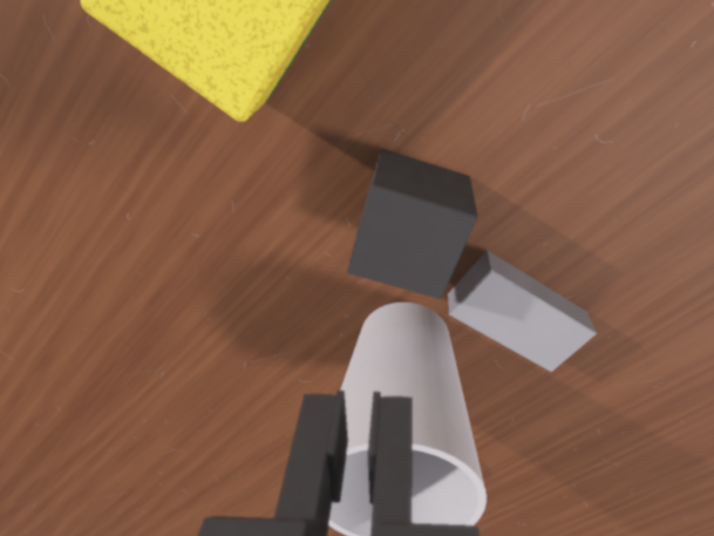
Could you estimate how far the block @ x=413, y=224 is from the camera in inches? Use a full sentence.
In camera coordinates, the block @ x=413, y=224 has a depth of 7.4 in.
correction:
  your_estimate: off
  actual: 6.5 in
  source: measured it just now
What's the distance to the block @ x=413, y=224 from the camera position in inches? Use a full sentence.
Seen from the camera, the block @ x=413, y=224 lies at a depth of 6.5 in.
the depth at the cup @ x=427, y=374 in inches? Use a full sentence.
Measured from the camera, the cup @ x=427, y=374 is 7.3 in away.
